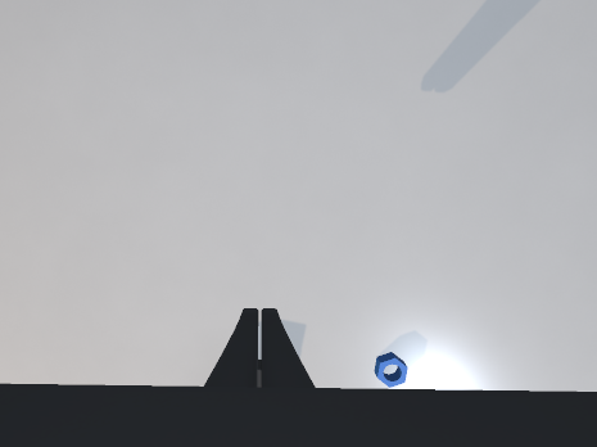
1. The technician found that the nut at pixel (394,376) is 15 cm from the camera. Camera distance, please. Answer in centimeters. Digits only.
15
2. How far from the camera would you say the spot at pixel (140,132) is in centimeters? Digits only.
13.8
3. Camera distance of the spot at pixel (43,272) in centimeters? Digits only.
14.2
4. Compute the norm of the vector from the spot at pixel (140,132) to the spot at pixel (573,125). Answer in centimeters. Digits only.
14.7
